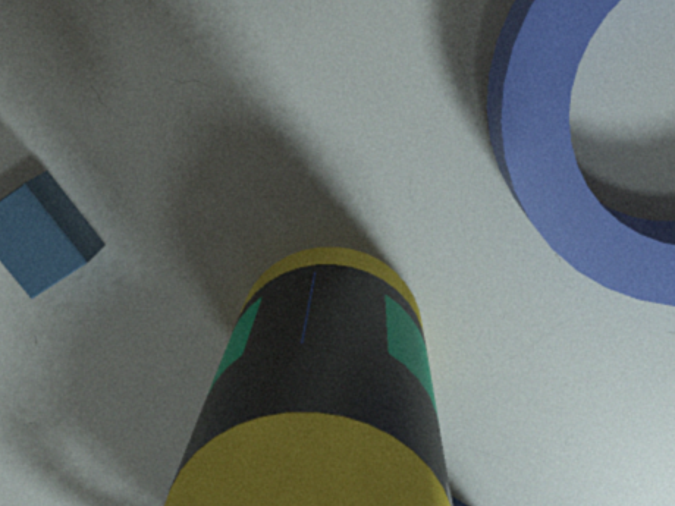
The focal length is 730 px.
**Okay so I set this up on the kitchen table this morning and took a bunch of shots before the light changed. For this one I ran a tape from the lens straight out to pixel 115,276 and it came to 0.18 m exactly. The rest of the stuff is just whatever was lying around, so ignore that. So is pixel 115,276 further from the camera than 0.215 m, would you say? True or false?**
false

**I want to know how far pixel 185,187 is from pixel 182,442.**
It comes to 0.07 m.

